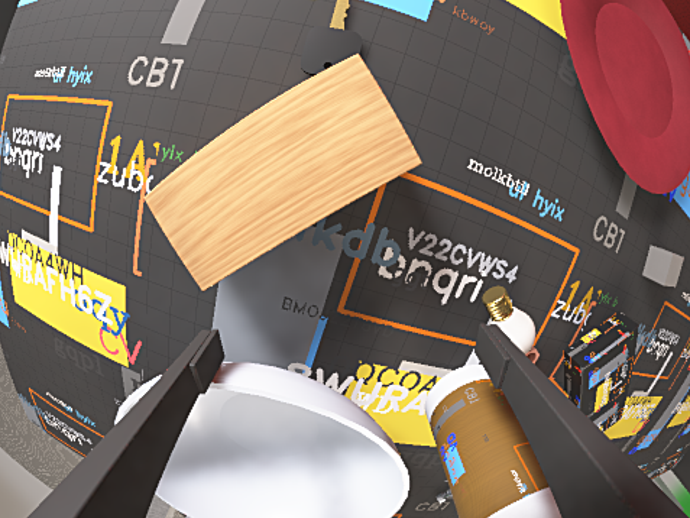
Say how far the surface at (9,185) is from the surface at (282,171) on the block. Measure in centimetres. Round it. roughly 24 cm
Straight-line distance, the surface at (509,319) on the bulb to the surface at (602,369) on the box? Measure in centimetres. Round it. roughly 11 cm
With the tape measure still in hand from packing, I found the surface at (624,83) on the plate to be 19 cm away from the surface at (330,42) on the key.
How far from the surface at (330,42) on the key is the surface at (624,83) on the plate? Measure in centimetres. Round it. 19 cm
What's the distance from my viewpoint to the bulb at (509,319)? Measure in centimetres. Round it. roughly 14 cm
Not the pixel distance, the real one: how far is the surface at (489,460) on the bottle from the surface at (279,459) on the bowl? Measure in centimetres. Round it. roughly 15 cm
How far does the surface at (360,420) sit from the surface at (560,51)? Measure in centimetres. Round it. roughly 22 cm
